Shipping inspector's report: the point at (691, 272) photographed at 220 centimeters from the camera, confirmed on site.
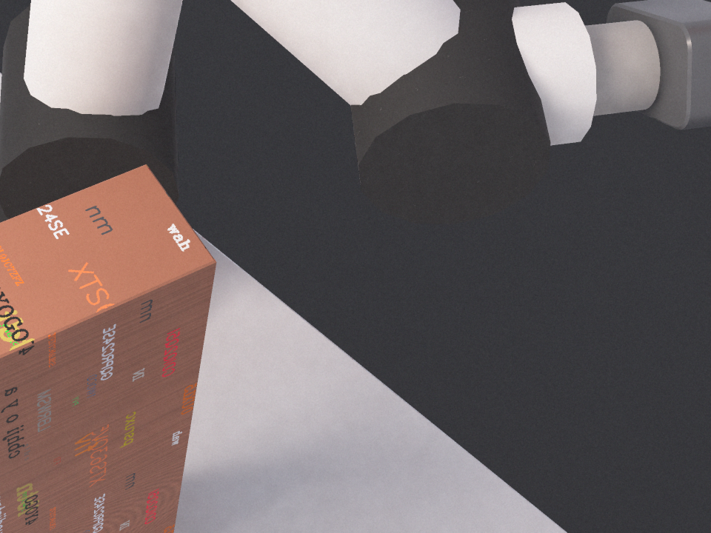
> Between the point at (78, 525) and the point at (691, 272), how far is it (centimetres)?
about 164.6 centimetres
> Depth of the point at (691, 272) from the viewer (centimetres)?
220 centimetres
